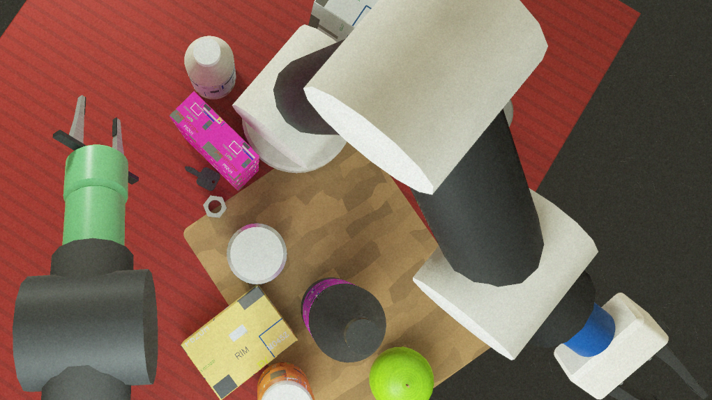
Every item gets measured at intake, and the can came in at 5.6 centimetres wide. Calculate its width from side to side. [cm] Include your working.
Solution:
Real size ≈ 5.6 cm, as given
There's nothing to calculate: the width is 5.6 cm.
